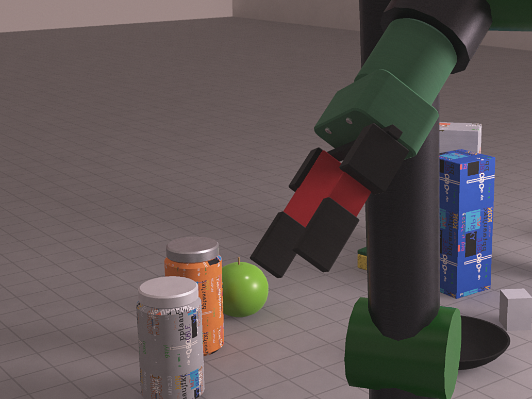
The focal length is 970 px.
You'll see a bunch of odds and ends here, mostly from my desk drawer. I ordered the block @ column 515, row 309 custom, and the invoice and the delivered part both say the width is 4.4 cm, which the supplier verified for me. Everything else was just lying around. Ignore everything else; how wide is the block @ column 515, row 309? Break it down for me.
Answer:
Physical span ≈ 4.4 cm, as given
No estimate is needed, so the answer is 4.4 cm.
